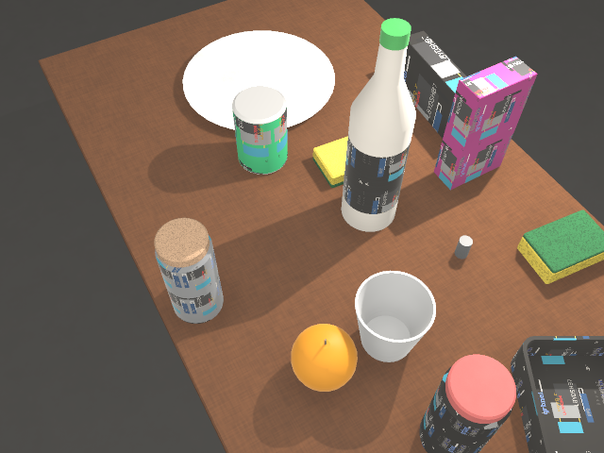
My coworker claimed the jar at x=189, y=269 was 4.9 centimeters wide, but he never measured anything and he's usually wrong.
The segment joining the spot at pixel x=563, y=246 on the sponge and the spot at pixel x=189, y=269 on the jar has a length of 47.5 centimeters.
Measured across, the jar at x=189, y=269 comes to 5.8 centimeters.
